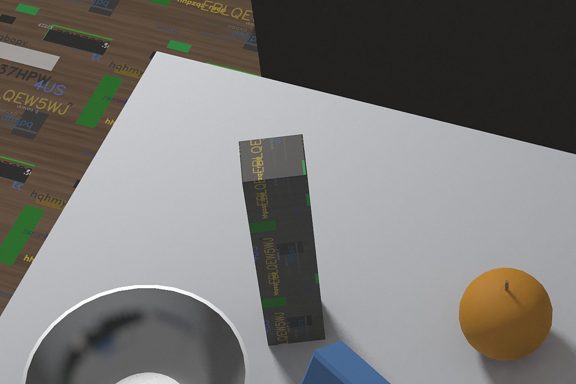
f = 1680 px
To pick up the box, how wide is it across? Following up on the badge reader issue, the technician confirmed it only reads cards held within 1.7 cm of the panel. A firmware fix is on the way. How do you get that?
Distance from the camera ≈ 116.5 cm
Opposite edges: (252, 243), (313, 236)
Span in the image = √((313 - 252)² + (243 - 236)²) = 61 px
Real span = distance from the camera × span in the image / focal length = 116.5 × 61 / 1680 = 4.2 cm
